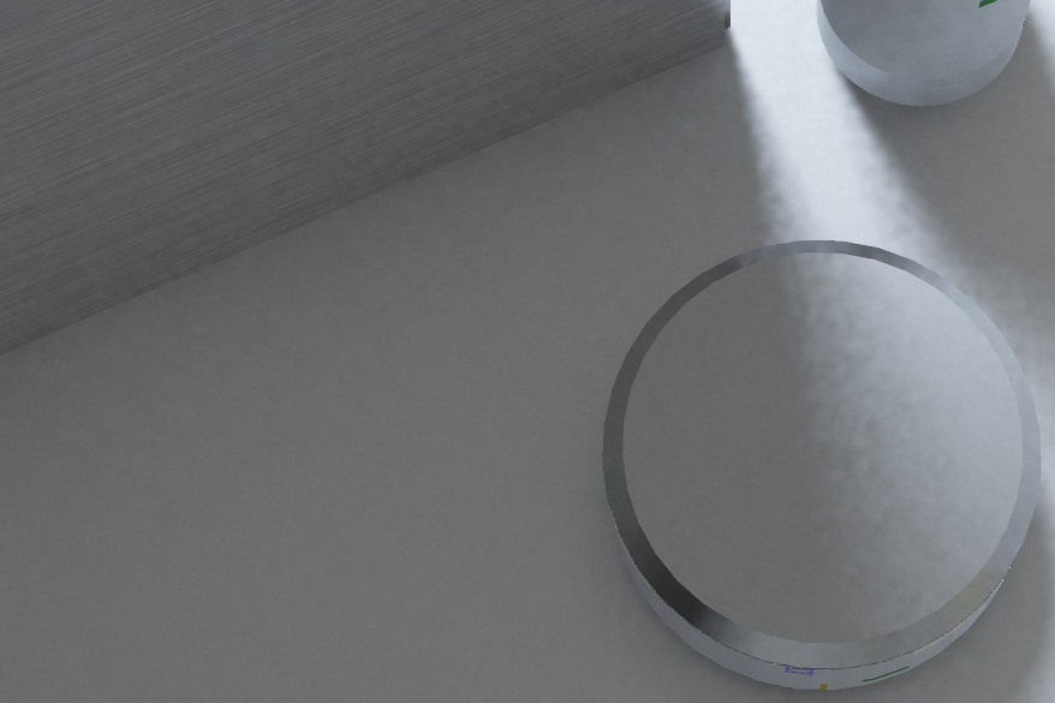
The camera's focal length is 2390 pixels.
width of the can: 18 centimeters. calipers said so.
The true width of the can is 18 centimeters.
